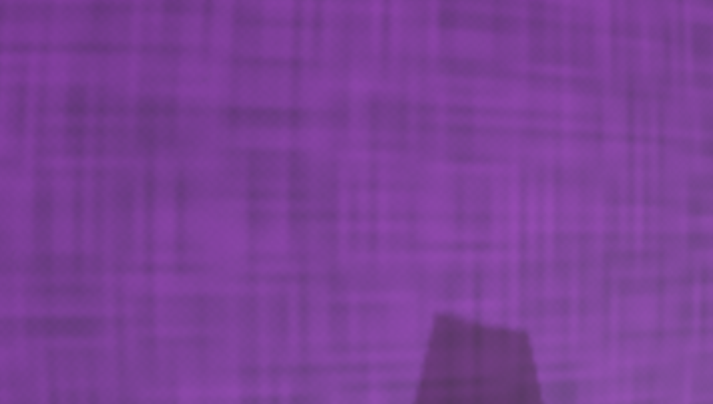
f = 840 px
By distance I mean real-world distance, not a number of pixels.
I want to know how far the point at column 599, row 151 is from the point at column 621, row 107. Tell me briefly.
About 1.5 centimetres apart.

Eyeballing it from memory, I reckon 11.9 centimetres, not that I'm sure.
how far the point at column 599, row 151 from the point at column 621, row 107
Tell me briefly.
About 1.5 centimetres.

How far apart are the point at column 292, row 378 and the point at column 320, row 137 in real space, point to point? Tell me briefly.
roughly 6.2 centimetres

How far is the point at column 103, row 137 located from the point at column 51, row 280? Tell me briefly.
About 3.8 centimetres apart.

